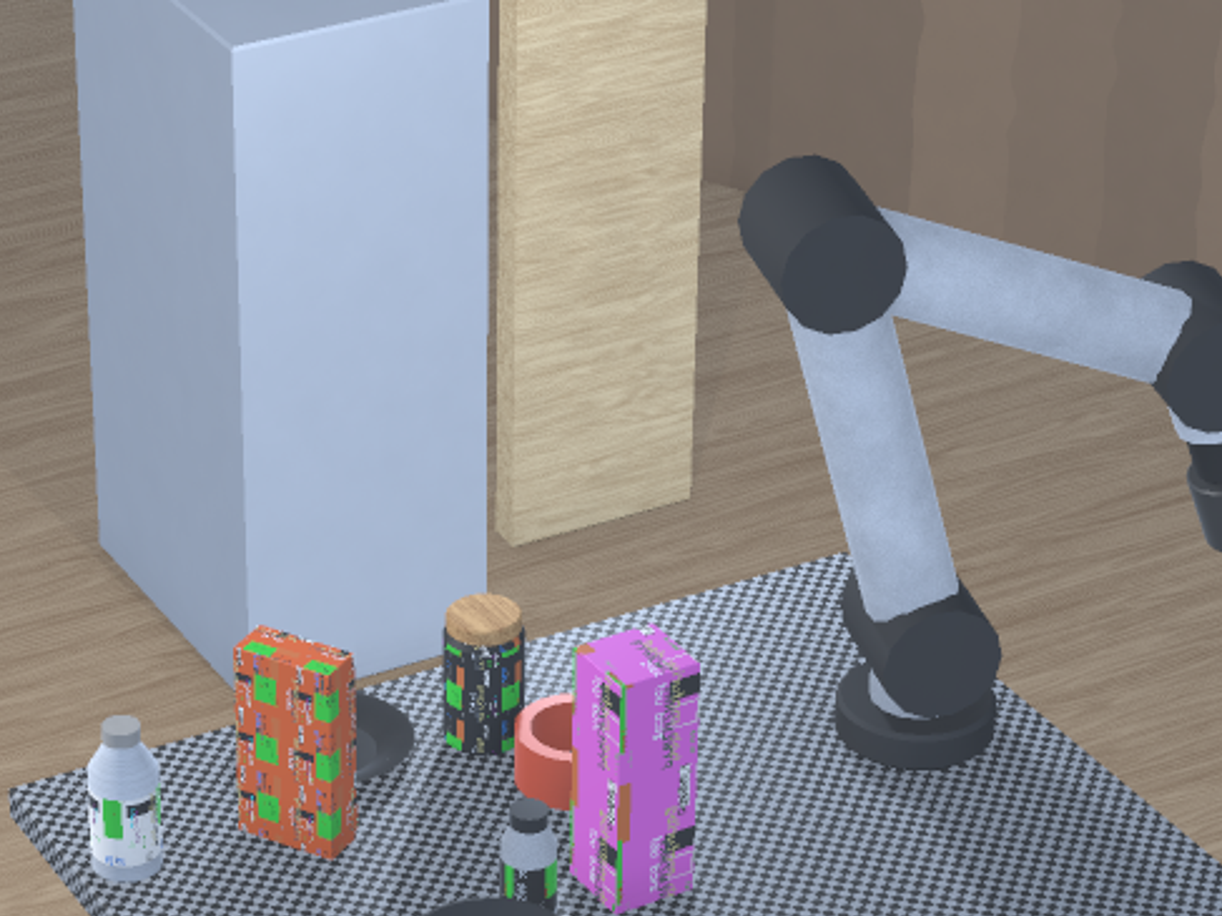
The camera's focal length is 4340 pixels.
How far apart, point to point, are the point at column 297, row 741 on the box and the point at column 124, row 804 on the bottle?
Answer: 0.14 meters
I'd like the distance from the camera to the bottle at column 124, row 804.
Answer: 3.37 meters
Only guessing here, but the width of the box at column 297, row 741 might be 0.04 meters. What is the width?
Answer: 0.1 meters
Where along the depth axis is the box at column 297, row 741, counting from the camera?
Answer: 3.4 meters
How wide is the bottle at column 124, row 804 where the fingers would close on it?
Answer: 0.05 meters
